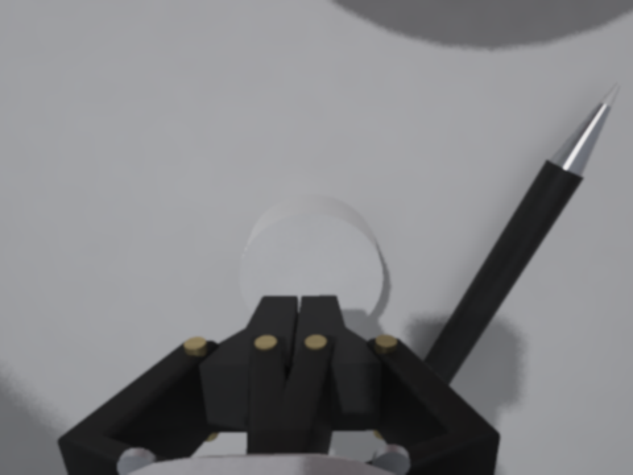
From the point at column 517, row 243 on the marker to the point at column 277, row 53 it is 10.6cm.
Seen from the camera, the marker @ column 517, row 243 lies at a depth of 16.8cm.
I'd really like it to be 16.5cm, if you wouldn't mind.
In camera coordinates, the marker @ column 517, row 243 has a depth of 16.8cm.
